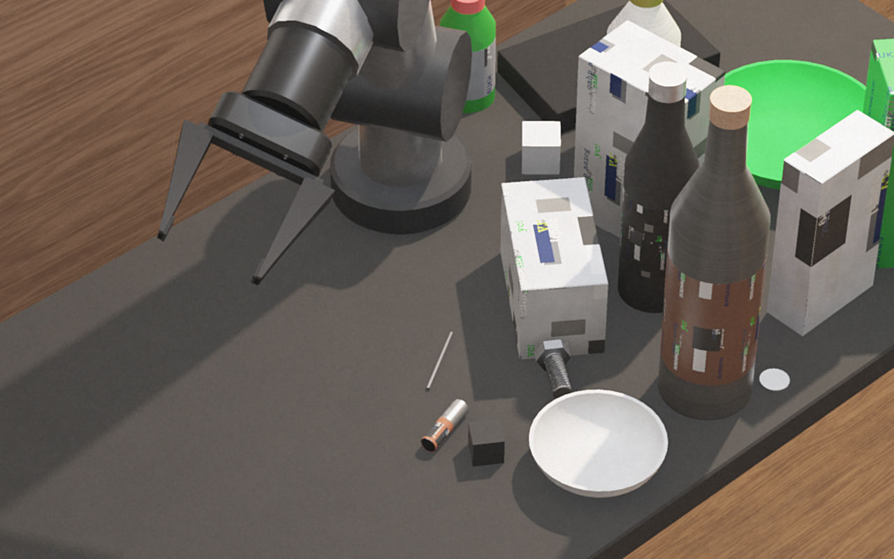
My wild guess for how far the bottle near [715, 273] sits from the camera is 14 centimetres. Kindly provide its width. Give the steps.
Depth ≈ 204.5 cm
Opposite edges: (668, 249), (766, 256)
Span in the image = √((766 − 668)² + (256 − 249)²) = 98 px
Focal length ≈ 2680 px
Real span = depth × span in the image / focal length = 204.5 × 98 / 2680 = 7.5 cm
